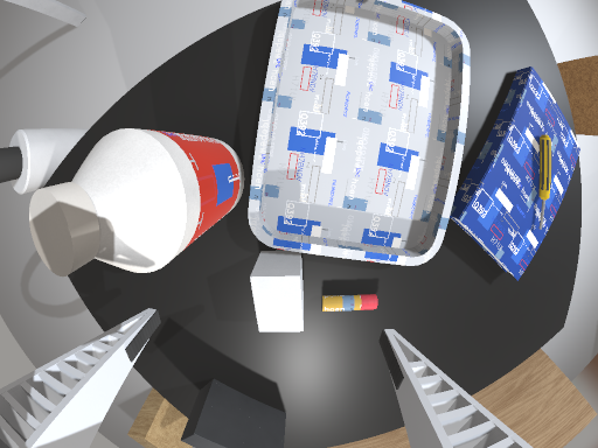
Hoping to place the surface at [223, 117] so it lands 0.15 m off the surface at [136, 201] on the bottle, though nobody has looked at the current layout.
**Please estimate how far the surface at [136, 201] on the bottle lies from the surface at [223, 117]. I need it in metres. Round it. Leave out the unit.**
0.13

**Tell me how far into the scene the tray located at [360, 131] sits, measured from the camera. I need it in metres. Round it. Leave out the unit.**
0.17

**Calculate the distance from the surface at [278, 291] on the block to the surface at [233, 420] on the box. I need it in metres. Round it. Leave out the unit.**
0.21

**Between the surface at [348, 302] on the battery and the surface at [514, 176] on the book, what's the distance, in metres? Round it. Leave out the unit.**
0.19

